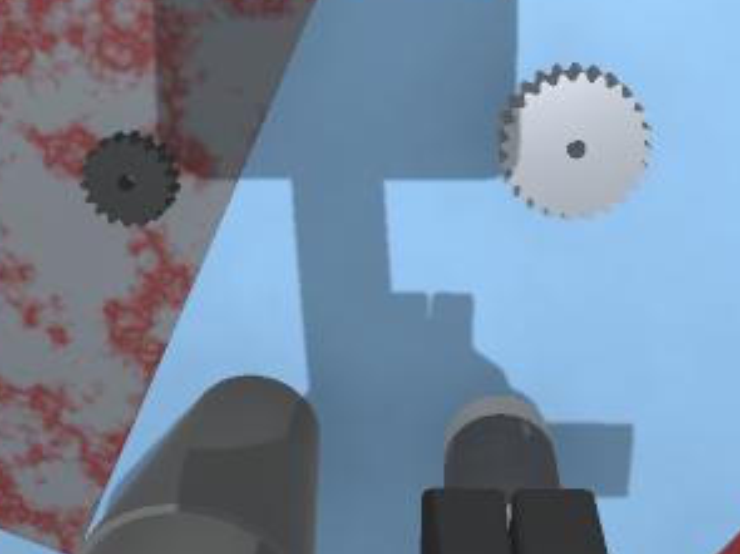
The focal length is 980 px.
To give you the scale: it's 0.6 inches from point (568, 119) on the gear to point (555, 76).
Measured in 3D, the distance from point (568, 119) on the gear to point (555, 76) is 0.6 inches.
